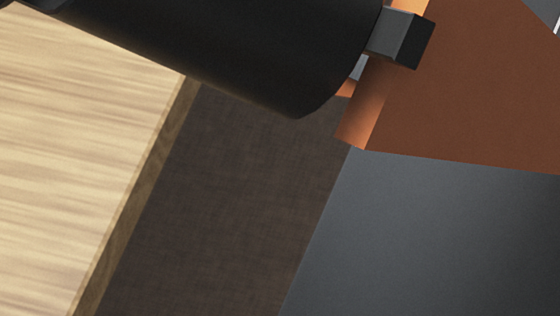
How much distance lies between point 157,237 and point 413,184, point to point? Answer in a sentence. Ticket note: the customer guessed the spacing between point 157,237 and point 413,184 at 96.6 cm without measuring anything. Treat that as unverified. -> The direct distance between point 157,237 and point 413,184 works out to 137.3 cm.
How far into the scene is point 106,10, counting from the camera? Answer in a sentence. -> Point 106,10 sits 30.5 cm from the camera.
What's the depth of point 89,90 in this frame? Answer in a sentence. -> In camera coordinates, point 89,90 has a depth of 79.2 cm.
